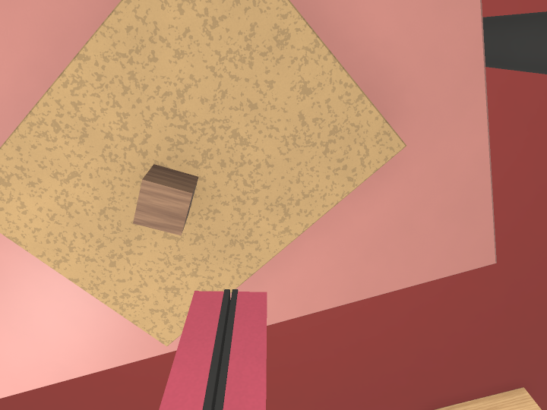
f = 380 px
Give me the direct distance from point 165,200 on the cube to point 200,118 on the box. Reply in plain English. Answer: Somewhere around 1.9in.
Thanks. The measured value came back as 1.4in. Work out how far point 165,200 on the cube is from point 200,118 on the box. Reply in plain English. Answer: I'll go with the given 1.4in.
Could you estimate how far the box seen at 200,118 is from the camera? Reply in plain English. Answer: The depth is 6in.
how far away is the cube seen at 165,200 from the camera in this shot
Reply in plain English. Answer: Depth: 5.7in.
